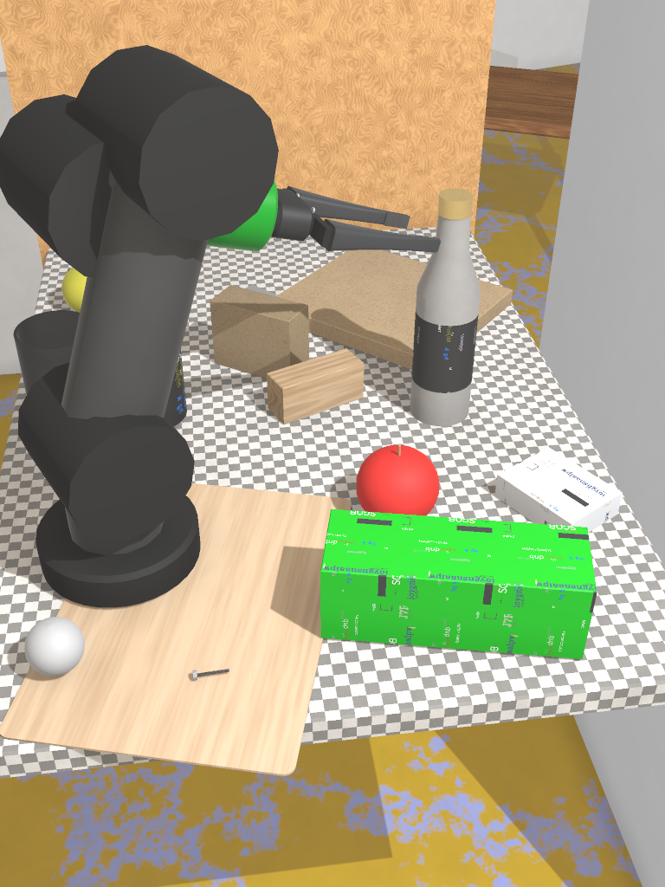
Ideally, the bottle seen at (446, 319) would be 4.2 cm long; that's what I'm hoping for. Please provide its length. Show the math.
Depth ≈ 94.9 cm
Edge pixels: (440, 426), (454, 188)
Apparent span = √((454 − 440)² + (426 − 188)²) = 238 px
Focal length ≈ 1000 px
Actual span = depth × apparent span ÷ focal length = 94.9 × 238 ÷ 1000 = 22.6 cm
